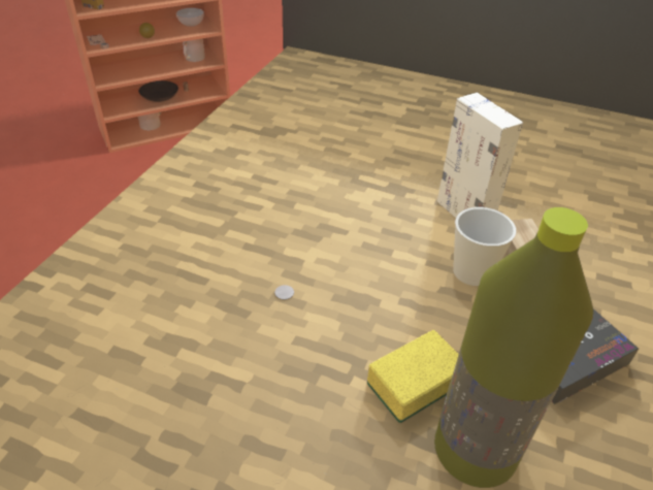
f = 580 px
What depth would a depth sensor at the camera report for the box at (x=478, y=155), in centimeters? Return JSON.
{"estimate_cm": 80.4}

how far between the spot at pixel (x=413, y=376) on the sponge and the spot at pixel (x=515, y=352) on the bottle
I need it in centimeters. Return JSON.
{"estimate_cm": 20.8}

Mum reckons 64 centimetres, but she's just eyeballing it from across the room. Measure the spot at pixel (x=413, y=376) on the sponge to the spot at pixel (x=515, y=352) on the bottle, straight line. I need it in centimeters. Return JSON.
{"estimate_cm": 20.8}

